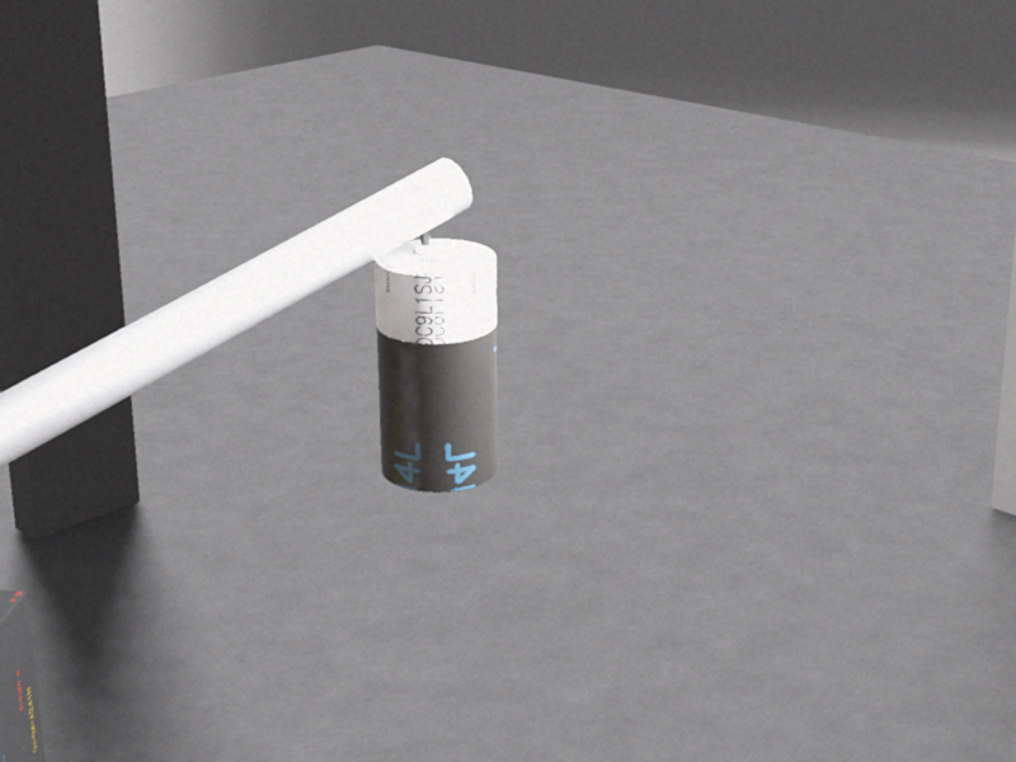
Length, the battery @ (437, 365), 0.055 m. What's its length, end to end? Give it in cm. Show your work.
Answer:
Physical size ≈ 5.5 cm (your figure)
There's nothing to calculate: the length is 5.5 cm.
